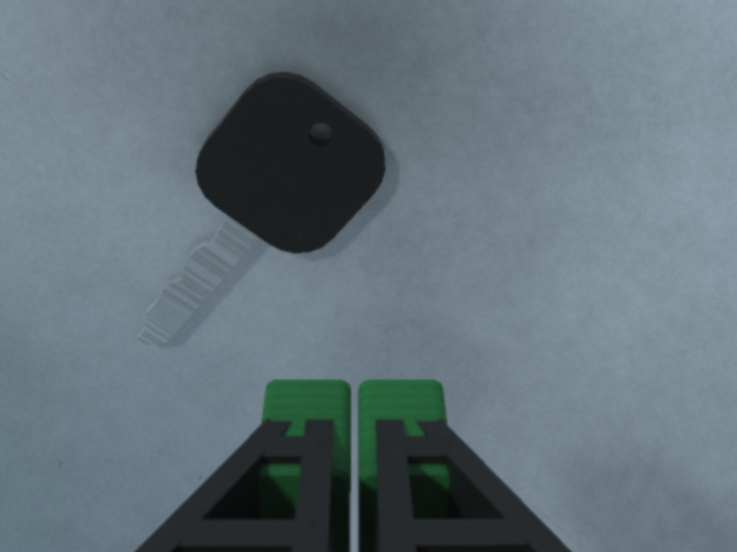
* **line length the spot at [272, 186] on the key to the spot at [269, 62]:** 2 centimeters
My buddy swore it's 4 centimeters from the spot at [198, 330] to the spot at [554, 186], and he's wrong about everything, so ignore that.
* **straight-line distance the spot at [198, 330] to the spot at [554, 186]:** 7 centimeters
